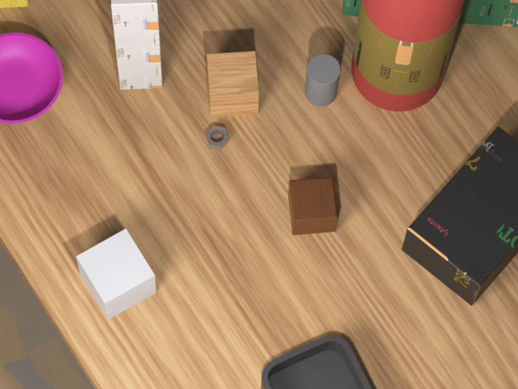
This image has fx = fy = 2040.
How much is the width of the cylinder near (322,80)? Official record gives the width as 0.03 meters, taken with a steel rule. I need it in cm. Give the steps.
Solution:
Real size ≈ 3.0 cm, as given
Answer: 3.0 cm
